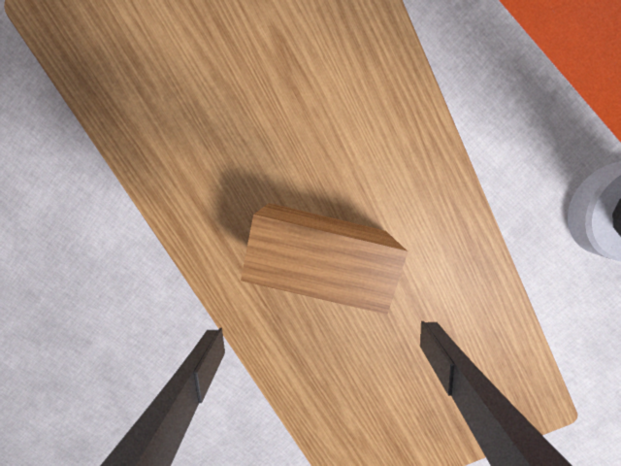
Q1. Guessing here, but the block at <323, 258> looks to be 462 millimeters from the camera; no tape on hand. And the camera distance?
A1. Approximately 218 millimeters

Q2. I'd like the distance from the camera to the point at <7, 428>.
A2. Approximately 349 millimeters

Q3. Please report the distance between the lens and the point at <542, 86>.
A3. Approximately 256 millimeters

